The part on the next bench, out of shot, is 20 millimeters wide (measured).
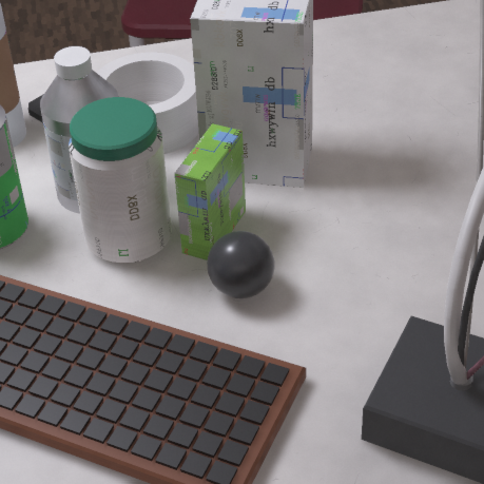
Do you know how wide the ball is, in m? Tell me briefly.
Roughly 0.052 m.
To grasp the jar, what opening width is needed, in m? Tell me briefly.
The jar: about 0.072 m.
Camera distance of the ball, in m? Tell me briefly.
0.848 m, roughly.
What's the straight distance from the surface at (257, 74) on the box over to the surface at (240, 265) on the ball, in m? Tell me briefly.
approx 0.169 m
